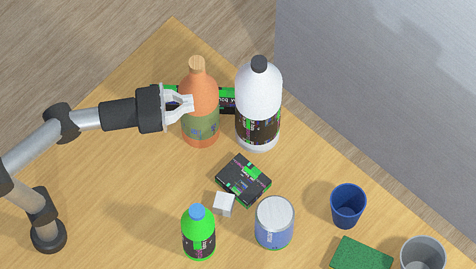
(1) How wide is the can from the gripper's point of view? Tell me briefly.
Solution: The true width of the can is 0.07 m.
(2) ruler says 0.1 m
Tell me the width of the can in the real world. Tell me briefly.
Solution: Width-wise, the can comes in at 0.1 m.
